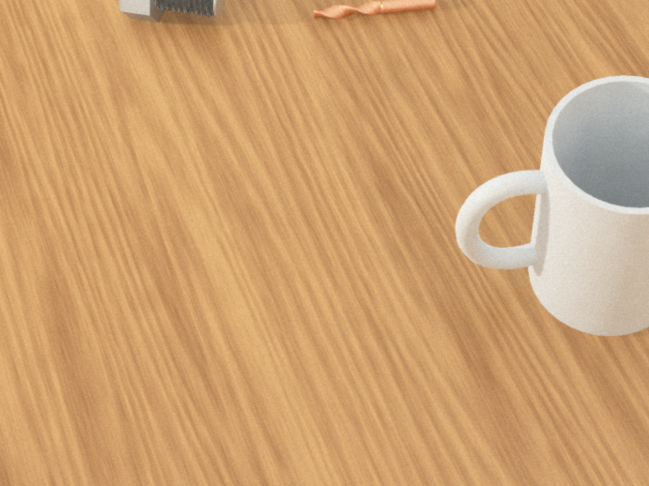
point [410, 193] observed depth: 26 inches
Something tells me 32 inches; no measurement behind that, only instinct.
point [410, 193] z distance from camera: 26 inches
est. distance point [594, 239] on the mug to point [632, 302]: 2 inches
